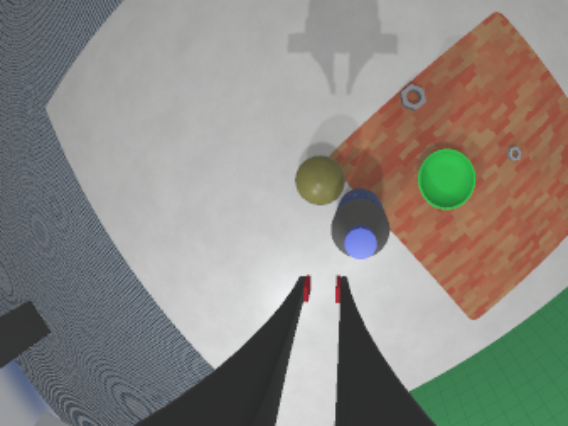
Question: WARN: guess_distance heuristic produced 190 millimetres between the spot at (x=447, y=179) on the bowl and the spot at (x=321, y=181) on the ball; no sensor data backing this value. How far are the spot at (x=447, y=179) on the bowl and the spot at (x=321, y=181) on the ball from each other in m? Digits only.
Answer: 0.186

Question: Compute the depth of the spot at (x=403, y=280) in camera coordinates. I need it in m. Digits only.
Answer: 0.444

